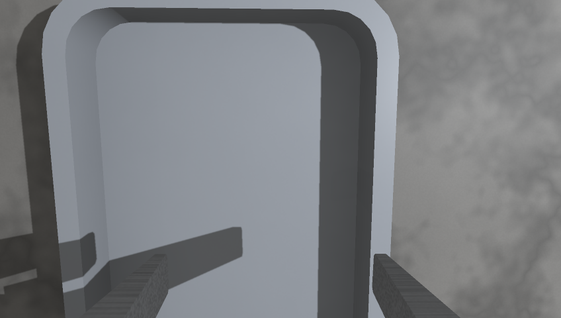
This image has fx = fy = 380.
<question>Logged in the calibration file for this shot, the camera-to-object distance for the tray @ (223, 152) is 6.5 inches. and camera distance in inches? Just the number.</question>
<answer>6.5</answer>
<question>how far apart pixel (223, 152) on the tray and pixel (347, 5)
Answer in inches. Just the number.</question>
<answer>3</answer>
